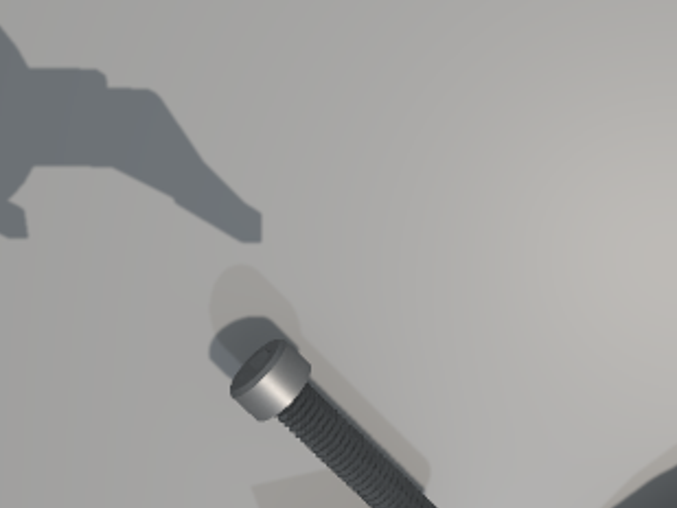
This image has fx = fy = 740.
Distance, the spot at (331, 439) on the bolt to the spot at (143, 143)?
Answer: 10.9 cm.
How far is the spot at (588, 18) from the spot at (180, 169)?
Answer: 12.4 cm.
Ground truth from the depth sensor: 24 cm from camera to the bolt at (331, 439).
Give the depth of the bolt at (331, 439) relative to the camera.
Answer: 24 cm.
